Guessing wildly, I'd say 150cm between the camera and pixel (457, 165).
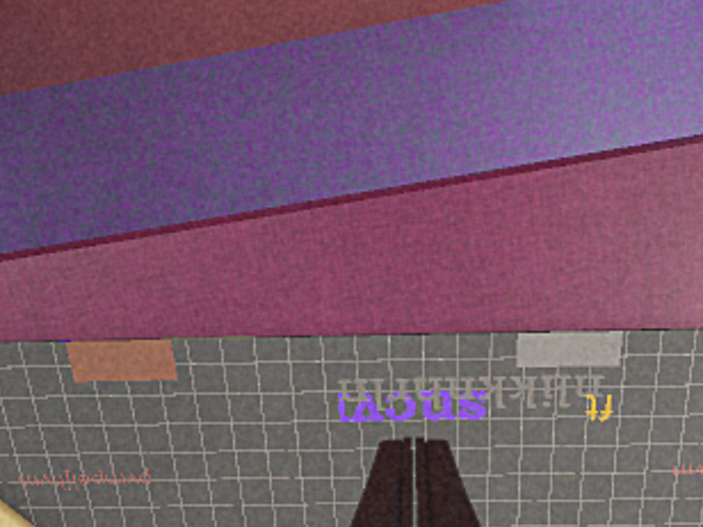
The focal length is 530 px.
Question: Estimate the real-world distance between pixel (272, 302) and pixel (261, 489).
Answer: About 9.6cm.

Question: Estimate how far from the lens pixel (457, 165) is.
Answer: About 113.4cm.

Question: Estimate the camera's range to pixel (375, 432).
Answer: About 24.8cm.

